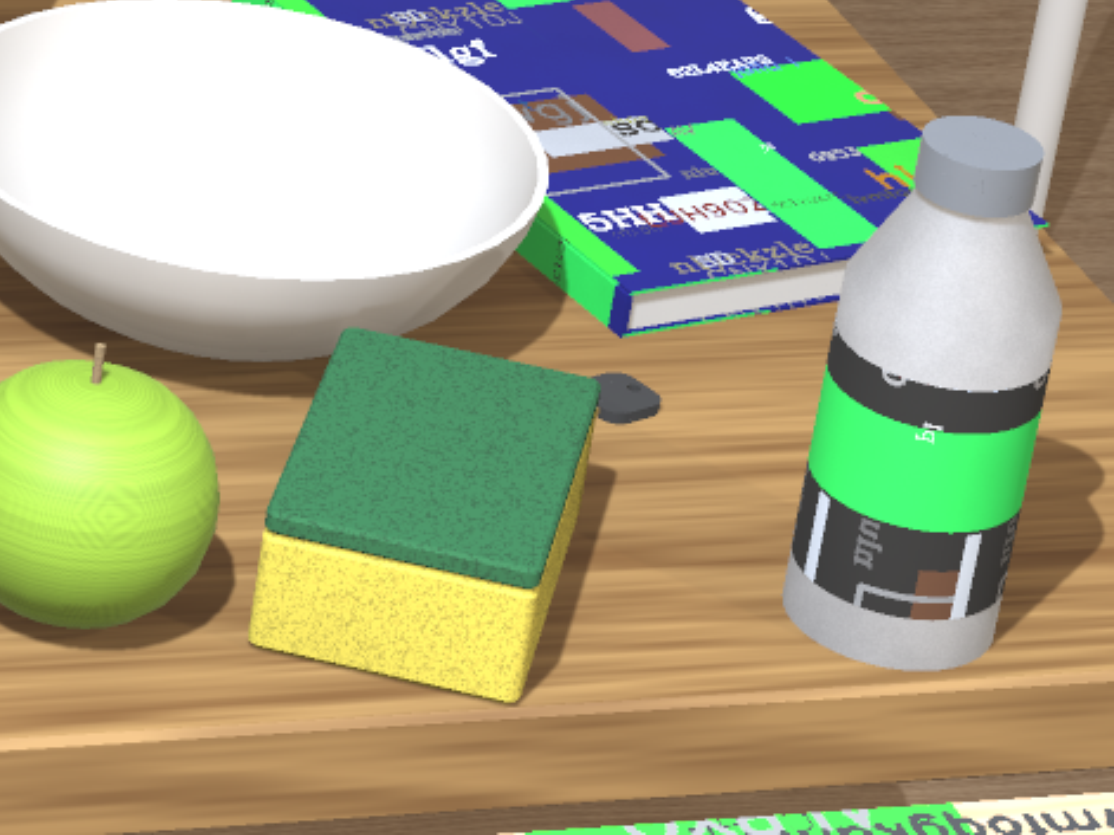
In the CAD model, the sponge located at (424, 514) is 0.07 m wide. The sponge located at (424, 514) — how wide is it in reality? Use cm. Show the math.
Physical size ≈ 7.0 cm (from the question)
No estimate is needed, so the answer is 7.0 cm.
